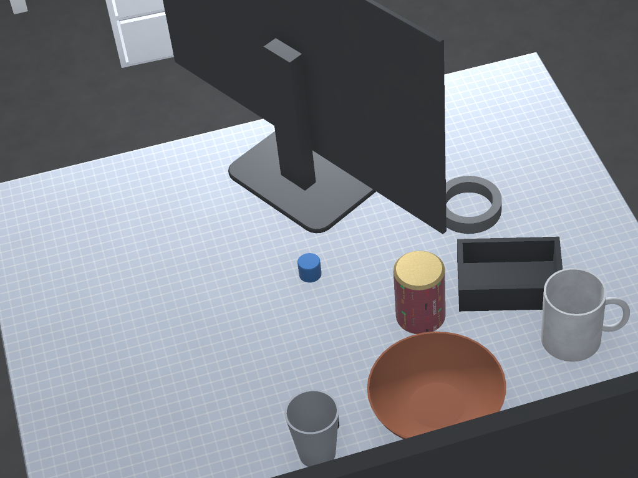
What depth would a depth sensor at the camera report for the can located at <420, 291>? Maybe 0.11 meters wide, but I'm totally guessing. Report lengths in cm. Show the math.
Actual size: about 7.1 cm
Edge pixels: (395, 292), (445, 291)
Size in the image = sqrt((445 - 395)^2 + (292 - 291)^2) = 50 px
Focal length: about 1450 px
Distance = focal length * actual size / size in the image = 1450 * 7.1 / 50 = 205.9 cm
